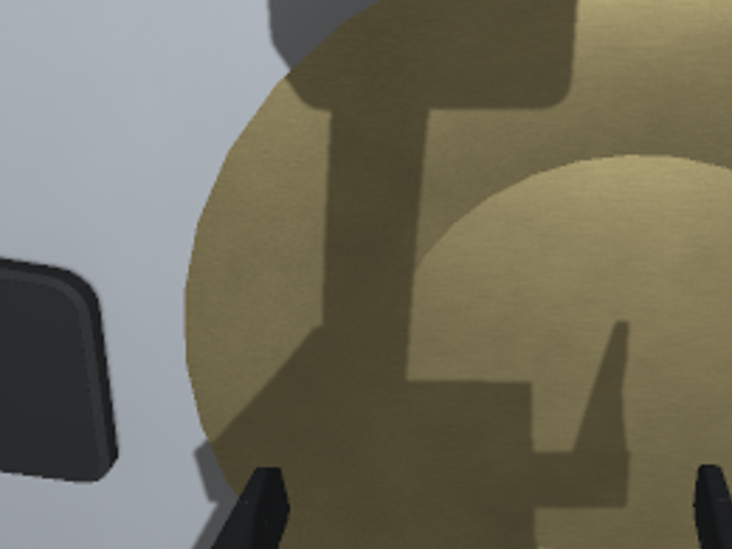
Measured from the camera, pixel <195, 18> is 196mm away.
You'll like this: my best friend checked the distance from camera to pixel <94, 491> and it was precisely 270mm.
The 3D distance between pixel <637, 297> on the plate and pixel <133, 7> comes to 134mm.
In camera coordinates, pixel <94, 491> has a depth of 270mm.
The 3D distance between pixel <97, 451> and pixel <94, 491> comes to 27mm.
